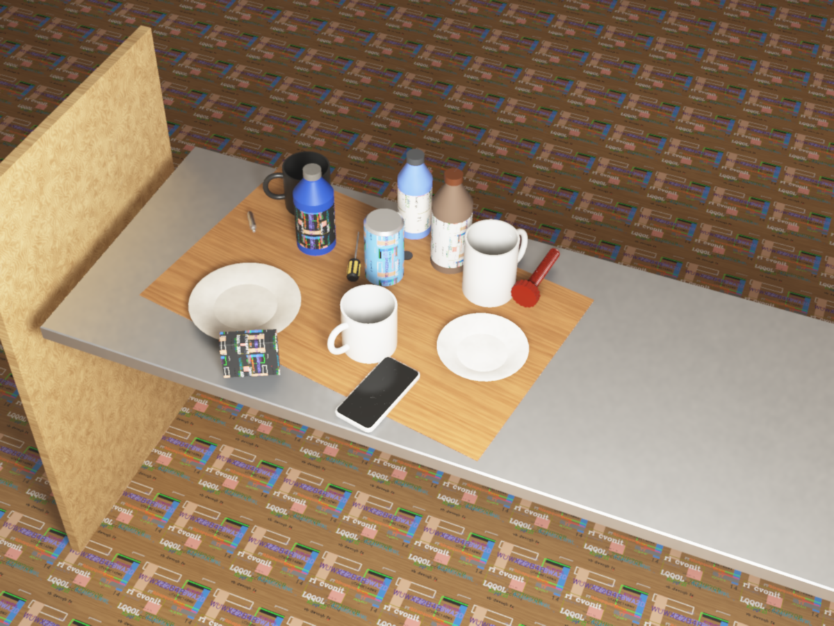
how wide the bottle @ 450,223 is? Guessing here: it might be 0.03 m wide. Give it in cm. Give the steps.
Distance ~ 199.9 cm
Edge pixels: (432, 220), (471, 221)
Size in the image = sqrt((471 - 432)**2 + (221 - 220)**2) = 39 px
Focal length ~ 1220 px
Physical size = distance * size in the image / focal length = 199.9 * 39 / 1220 = 6.4 cm
